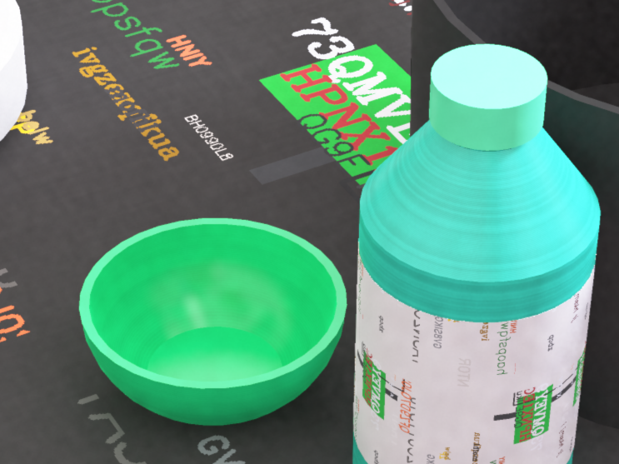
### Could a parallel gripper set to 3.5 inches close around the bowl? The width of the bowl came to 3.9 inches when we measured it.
No.

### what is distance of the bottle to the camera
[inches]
29 inches.

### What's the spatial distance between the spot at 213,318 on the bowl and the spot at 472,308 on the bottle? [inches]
7.1 inches.

